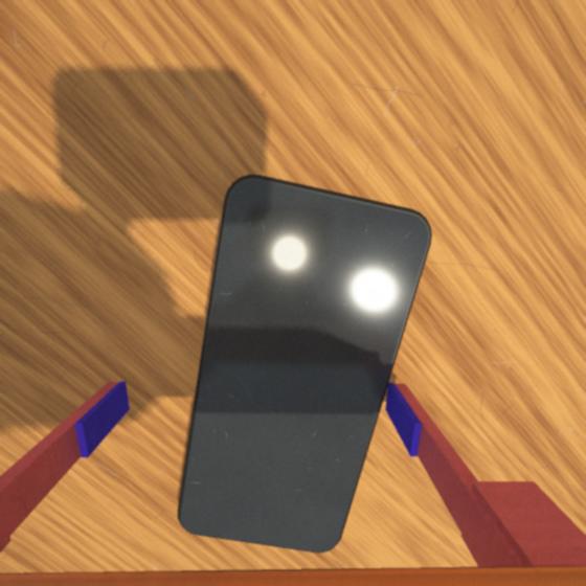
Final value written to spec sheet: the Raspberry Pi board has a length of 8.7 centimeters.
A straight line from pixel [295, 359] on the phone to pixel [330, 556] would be 10.6 centimeters long.
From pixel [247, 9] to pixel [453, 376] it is 14.8 centimeters.
